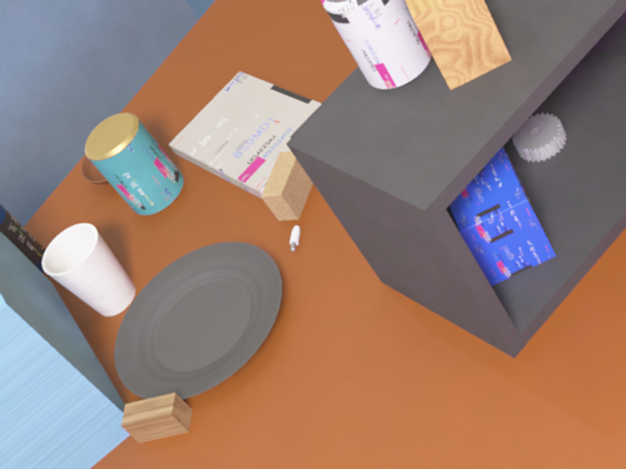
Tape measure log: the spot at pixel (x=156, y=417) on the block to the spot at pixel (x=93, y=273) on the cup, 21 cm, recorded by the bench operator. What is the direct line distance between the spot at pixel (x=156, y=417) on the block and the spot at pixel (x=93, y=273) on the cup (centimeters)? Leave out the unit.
21

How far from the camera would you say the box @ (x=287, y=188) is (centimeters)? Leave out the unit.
128

